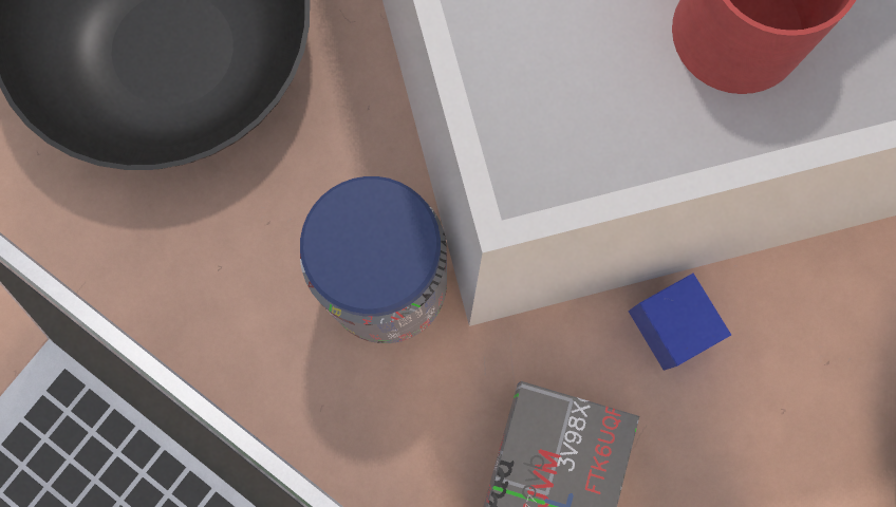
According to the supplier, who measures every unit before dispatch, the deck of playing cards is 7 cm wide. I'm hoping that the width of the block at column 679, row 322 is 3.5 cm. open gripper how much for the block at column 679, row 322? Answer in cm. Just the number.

4.2

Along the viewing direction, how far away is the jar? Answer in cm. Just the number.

43.1

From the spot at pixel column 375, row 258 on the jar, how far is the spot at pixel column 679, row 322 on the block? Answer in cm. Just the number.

18.5

